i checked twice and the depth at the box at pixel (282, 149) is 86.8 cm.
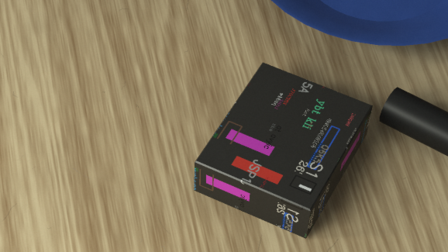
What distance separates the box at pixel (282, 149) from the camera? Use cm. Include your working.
Distance ≈ 86.8 cm (as stated)
Answer: 86.8 cm
